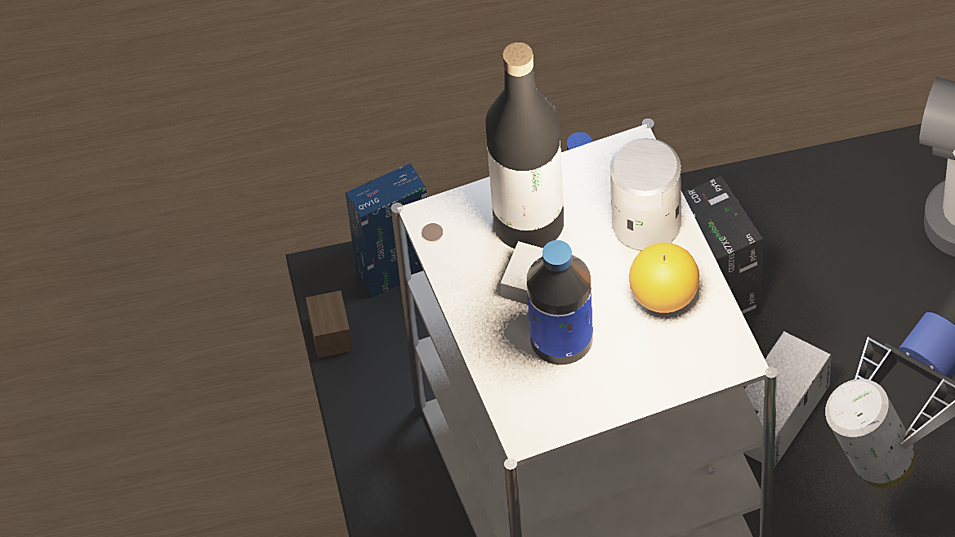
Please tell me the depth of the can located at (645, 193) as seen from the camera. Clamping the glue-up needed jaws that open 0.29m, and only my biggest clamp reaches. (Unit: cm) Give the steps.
Physical size: about 12.0 cm
Edge pixels: (645, 138), (645, 247)
Size in the image = 247 - 138 = 109 px
Focal length: about 3730 px
Depth = focal length * physical size / size in the image = 3730 * 12.0 / 109 = 410.6 cm
